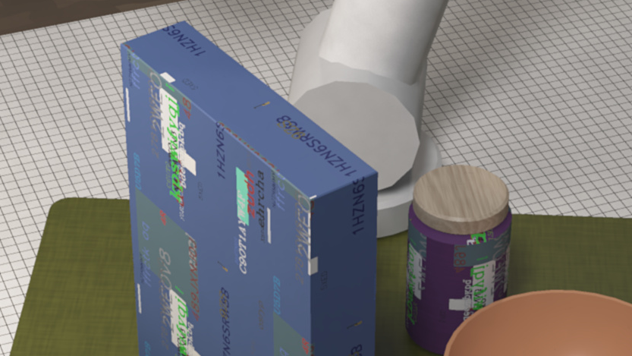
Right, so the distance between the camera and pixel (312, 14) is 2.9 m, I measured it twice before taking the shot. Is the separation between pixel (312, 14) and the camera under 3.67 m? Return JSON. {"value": true}
